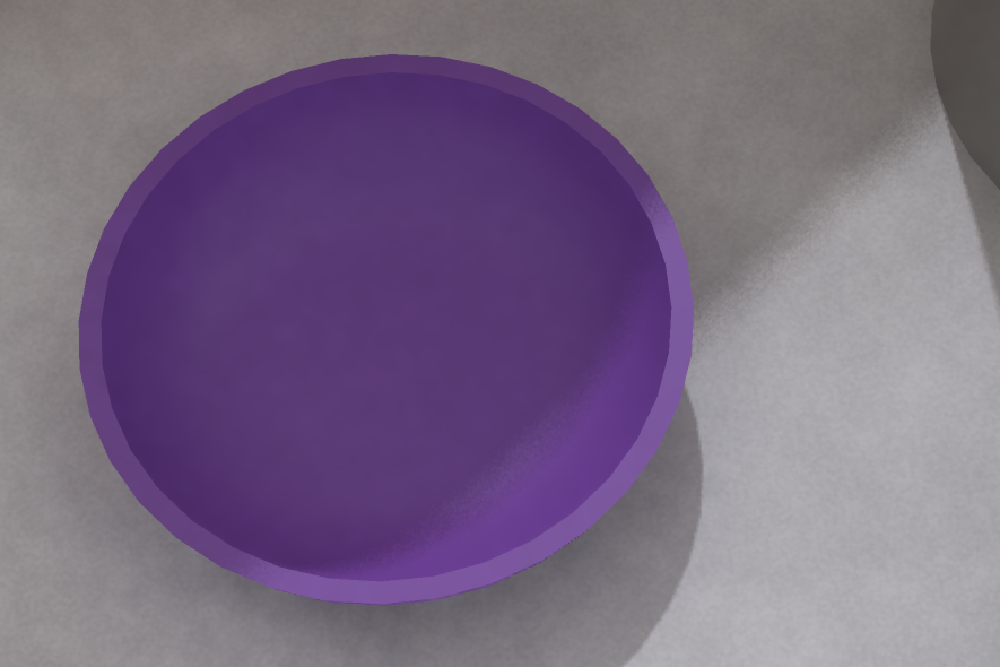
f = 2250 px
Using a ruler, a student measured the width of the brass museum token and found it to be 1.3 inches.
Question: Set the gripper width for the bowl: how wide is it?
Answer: about 3.2 inches

